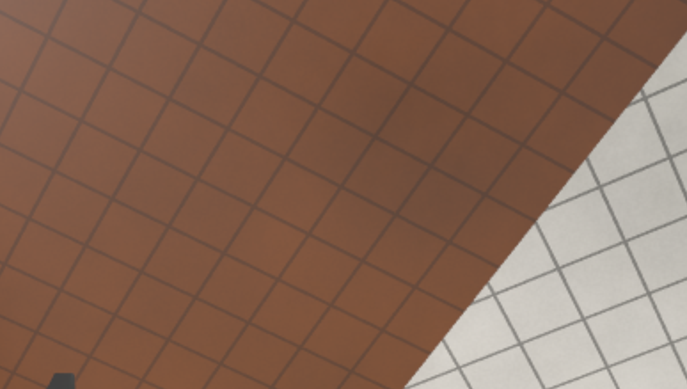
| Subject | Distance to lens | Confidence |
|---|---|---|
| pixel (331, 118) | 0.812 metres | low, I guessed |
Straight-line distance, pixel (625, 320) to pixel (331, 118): 0.089 metres.
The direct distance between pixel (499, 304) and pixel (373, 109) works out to 0.06 metres.
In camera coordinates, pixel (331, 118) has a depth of 0.242 metres.
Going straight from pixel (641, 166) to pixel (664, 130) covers 0.009 metres.
